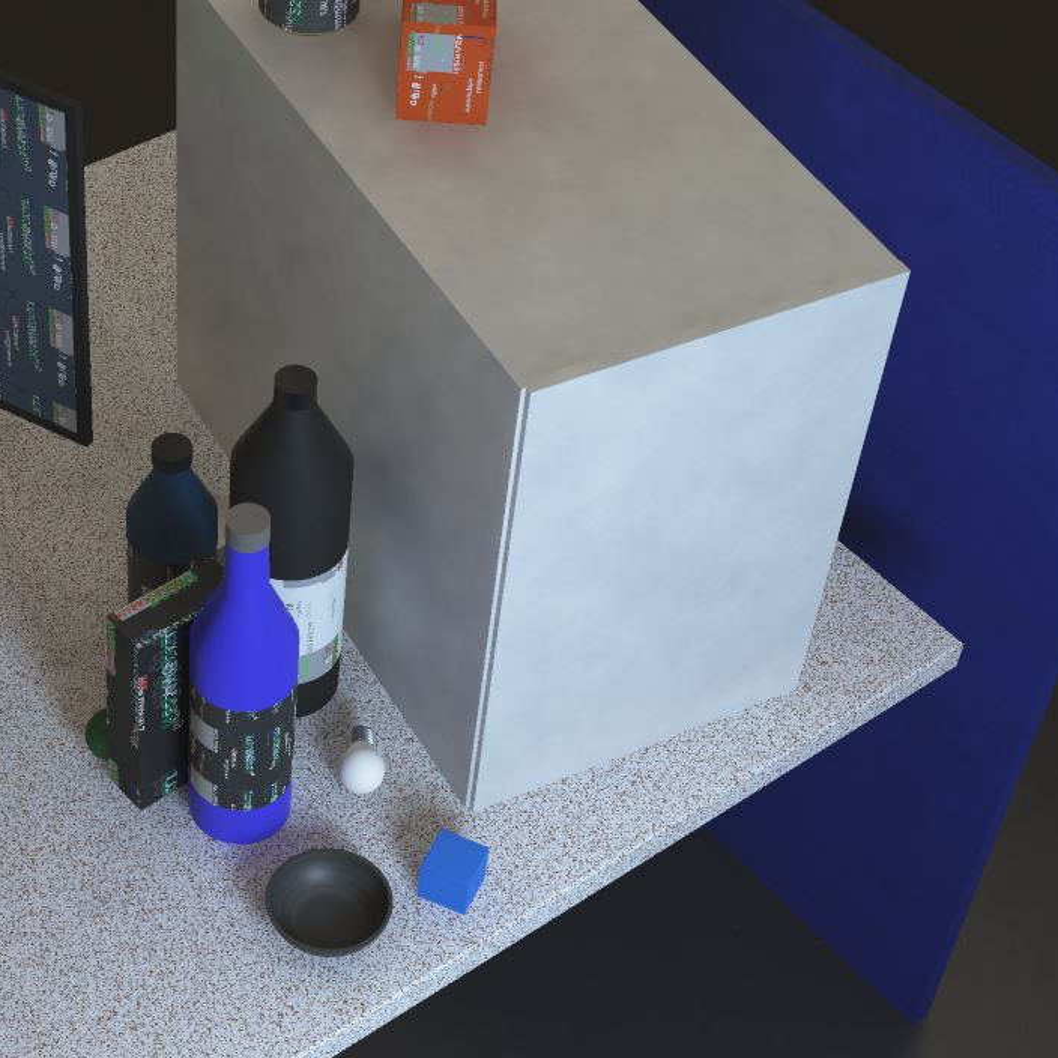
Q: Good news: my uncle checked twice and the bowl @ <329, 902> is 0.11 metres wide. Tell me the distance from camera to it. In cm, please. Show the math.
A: Physical span = 11.0 cm, as given
Edge pixels: (287, 859), (370, 943)
Span in the image = sqrt((370 - 287)**2 + (943 - 859)**2) = 118 px
Focal length ~ 2520 px
Depth = focal length * physical span / span in the image = 2520 * 11.0 / 118 = 234.9 cm
